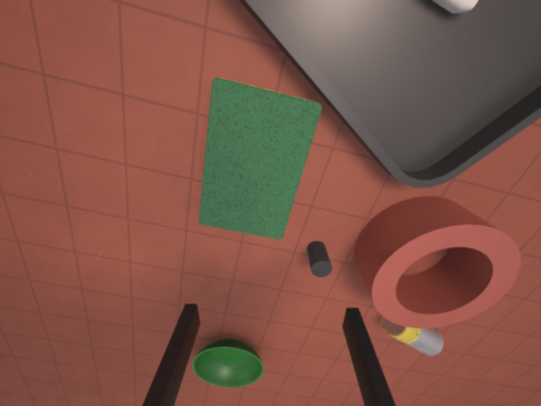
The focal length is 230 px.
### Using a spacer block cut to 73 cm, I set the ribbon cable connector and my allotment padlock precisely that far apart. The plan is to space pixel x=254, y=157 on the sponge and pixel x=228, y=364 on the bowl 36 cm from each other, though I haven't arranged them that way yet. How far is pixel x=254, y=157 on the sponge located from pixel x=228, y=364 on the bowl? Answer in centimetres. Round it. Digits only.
30

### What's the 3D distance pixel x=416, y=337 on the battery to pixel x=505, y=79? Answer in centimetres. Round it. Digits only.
25

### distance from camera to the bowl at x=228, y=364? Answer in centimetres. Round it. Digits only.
32

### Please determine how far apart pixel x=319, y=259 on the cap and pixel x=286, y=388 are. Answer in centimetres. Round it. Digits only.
28

